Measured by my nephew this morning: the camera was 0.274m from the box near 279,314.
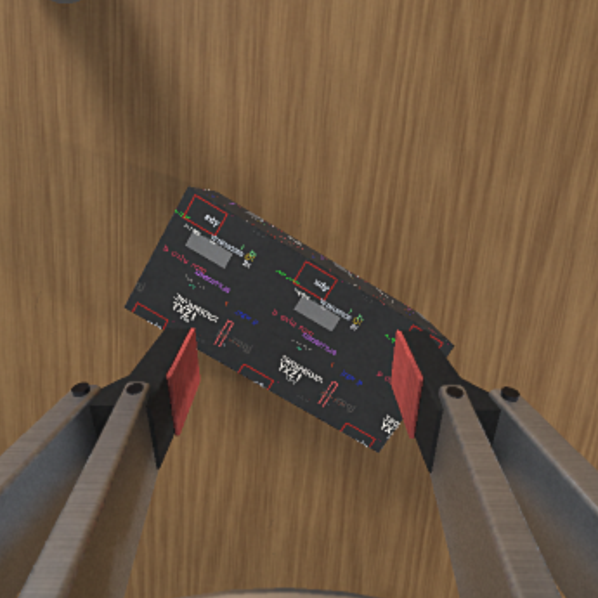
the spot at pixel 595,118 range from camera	0.317m
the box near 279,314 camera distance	0.274m
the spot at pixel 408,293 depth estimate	0.355m
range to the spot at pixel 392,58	0.309m
